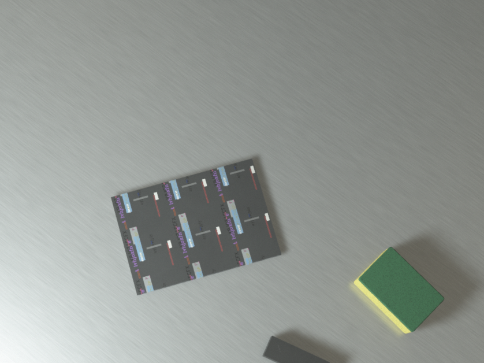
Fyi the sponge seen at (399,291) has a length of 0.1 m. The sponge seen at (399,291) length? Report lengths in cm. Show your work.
Physical size ≈ 10.0 cm (given)
Answer: 10.0 cm
